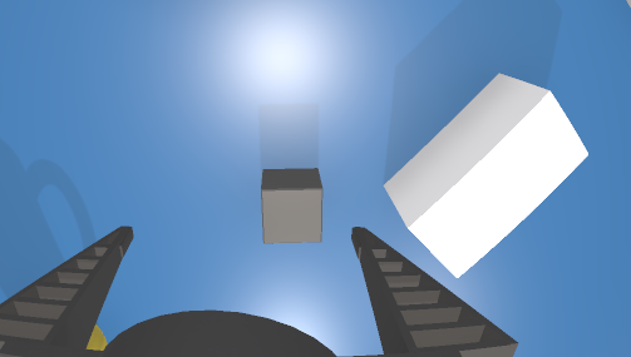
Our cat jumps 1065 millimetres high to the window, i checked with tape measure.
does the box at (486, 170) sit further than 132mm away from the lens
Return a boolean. True
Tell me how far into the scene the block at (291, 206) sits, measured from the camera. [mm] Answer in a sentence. Along the camera's viewing axis, the block at (291, 206) is 229mm out.
